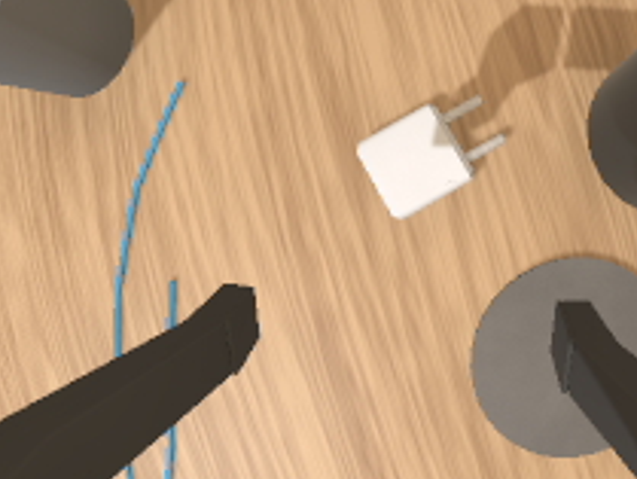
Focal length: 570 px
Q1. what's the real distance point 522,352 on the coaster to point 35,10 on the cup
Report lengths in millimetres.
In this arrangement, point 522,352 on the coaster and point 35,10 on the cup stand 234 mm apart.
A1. 234 mm

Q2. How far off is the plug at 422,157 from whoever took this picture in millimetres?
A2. 224 mm

